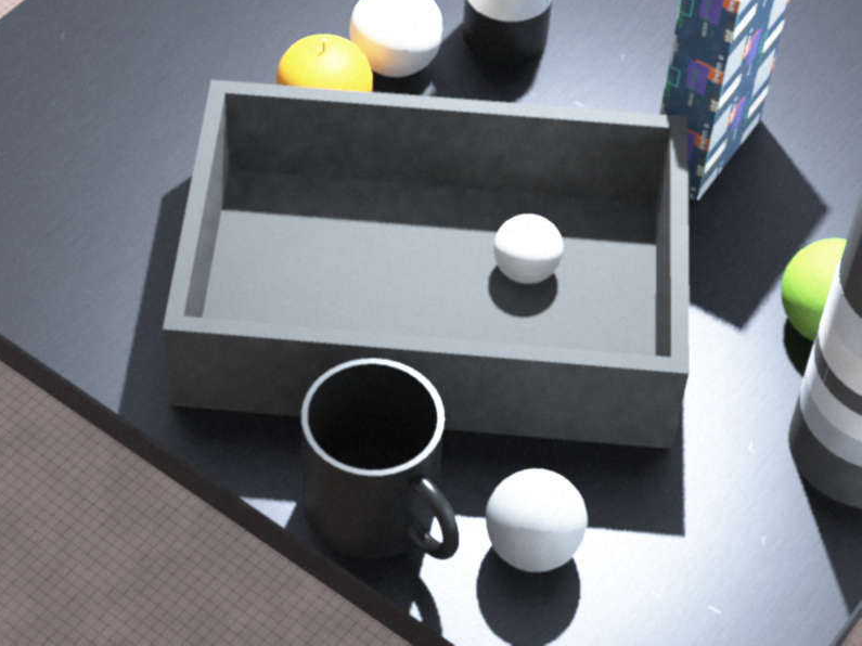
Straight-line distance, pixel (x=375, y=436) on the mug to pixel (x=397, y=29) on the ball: 0.3 m.
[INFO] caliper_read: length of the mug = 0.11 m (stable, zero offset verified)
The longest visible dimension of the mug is 0.11 m.
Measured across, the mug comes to 0.07 m.
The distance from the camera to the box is 1.21 m.
